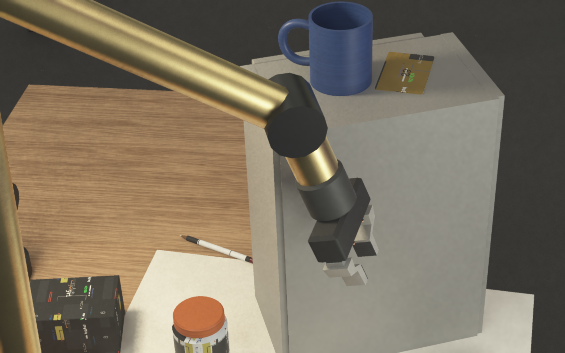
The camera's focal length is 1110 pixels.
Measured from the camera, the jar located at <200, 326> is 129.2 cm away.
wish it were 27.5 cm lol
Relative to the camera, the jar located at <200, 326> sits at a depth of 129.2 cm.
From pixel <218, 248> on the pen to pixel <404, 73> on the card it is 44 cm.
